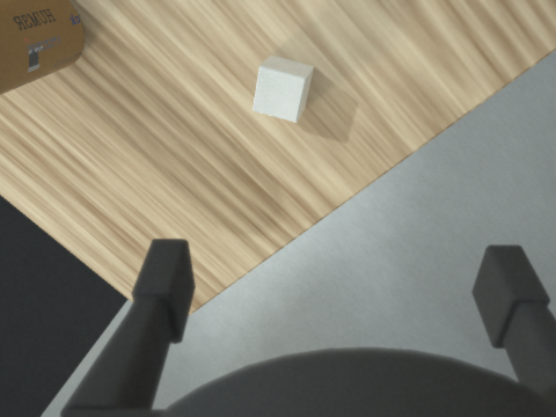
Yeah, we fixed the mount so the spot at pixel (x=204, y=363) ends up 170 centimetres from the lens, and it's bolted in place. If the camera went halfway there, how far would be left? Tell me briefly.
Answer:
Going by the figure you gave, it's 85 centimetres.
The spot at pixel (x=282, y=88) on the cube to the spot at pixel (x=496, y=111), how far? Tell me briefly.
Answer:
I get 91.3 centimetres.
